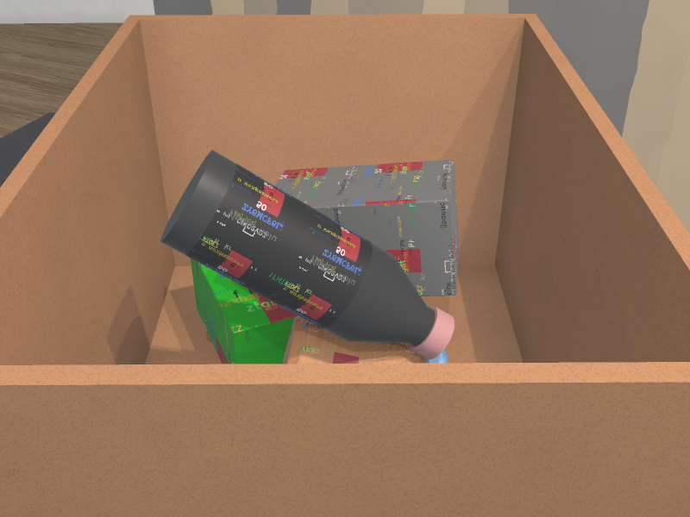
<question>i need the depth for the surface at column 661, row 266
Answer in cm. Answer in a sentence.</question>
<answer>The scene depth at the surface at column 661, row 266 is 33.4 centimeters.</answer>
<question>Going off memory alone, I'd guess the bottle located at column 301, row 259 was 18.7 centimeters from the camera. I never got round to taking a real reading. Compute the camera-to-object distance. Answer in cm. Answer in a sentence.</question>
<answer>Relative to the camera, the bottle located at column 301, row 259 sits at a depth of 43 centimeters.</answer>
